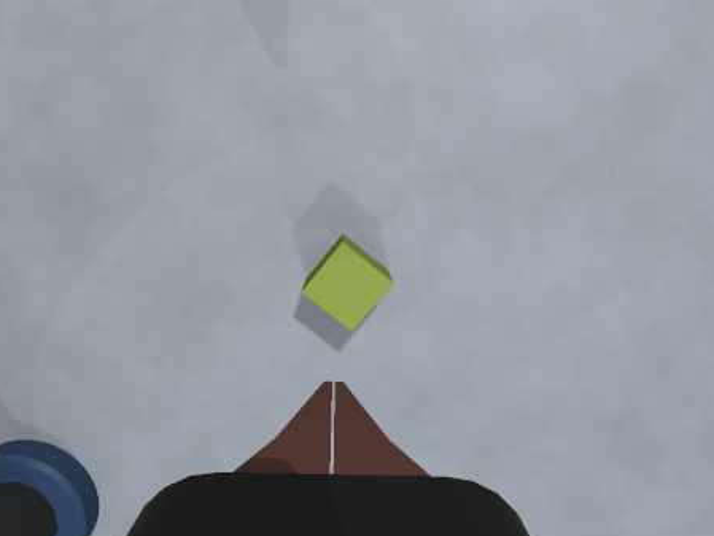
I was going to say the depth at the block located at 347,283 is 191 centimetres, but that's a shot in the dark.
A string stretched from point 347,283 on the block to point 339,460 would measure 16 centimetres.
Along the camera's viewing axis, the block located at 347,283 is 27 centimetres out.
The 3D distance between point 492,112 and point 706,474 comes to 27 centimetres.
